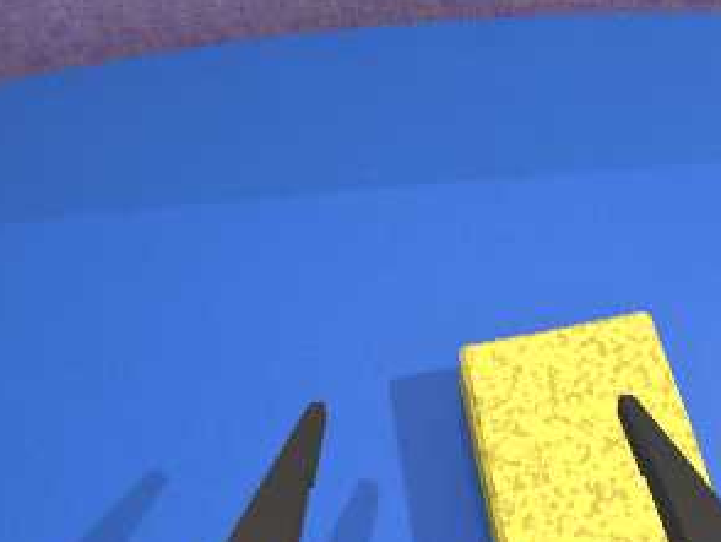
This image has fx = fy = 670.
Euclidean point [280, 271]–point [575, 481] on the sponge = 14.9 cm
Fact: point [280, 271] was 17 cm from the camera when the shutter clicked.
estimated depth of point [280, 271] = 17 cm
